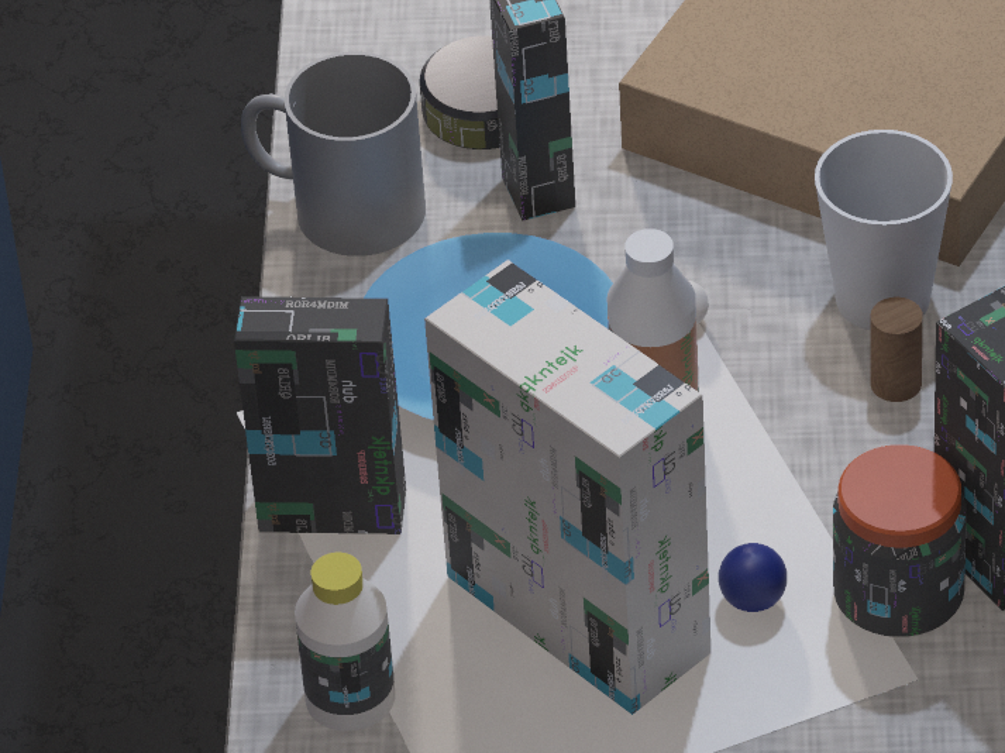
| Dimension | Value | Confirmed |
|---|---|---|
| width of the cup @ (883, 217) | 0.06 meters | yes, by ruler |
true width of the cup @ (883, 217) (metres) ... 0.06
